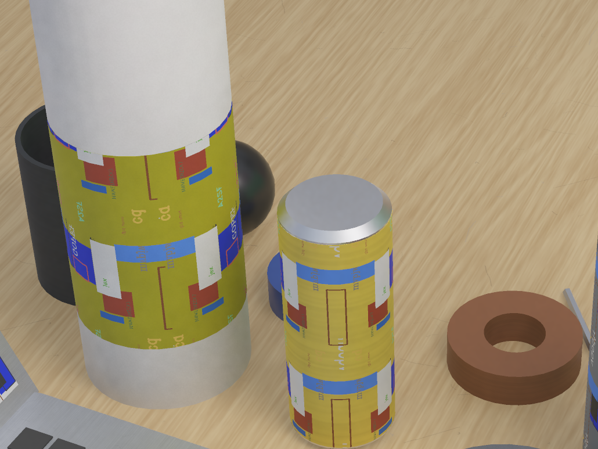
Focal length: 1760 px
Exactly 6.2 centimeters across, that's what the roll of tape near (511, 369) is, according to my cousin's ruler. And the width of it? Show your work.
Actual size = 6.2 cm (as stated)
There's nothing to calculate: the width is 6.2 cm.
